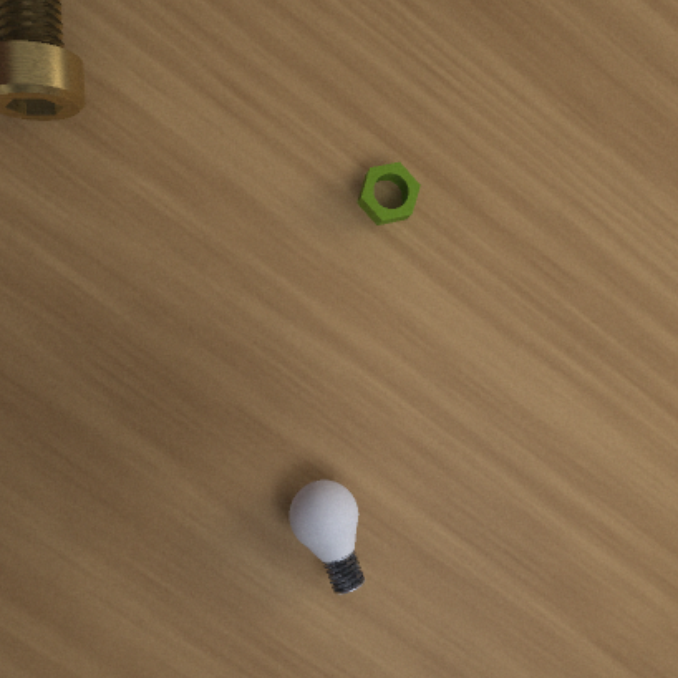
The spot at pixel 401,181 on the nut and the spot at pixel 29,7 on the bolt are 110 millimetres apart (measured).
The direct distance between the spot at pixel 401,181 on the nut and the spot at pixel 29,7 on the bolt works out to 110 millimetres.
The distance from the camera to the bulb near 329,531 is 203 millimetres.
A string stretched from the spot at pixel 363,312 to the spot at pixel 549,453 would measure 74 millimetres.
